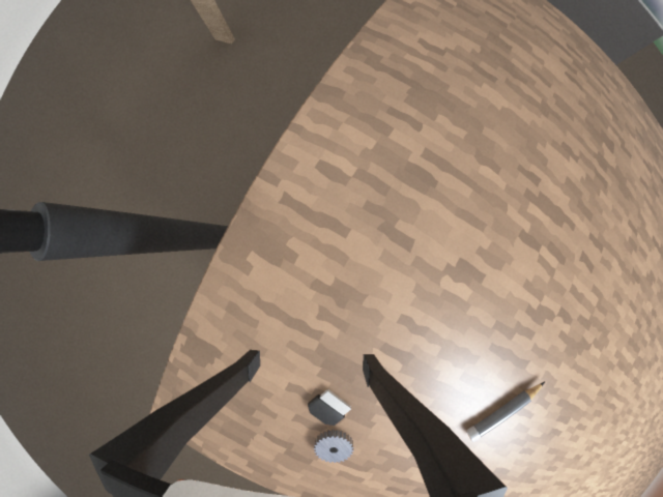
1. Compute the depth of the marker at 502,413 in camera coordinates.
24.2 centimetres
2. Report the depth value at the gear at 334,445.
24.9 centimetres
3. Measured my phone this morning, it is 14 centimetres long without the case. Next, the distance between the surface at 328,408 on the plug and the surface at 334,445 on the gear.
5.1 centimetres
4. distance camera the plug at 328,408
25.1 centimetres
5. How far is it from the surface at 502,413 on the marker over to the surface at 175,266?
132.5 centimetres
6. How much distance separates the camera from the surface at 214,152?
115.4 centimetres
